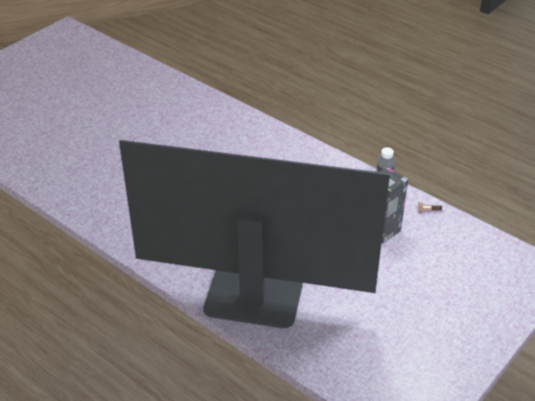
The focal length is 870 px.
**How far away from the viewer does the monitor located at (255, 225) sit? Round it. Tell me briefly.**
Roughly 1.9 metres from the viewpoint.

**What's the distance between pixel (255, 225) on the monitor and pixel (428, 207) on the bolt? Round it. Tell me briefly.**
My estimate is 0.6 metres.

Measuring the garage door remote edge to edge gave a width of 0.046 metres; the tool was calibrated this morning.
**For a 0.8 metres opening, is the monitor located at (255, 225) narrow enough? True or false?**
true

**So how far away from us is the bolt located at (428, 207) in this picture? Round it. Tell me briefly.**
The depth is 2.3 metres.

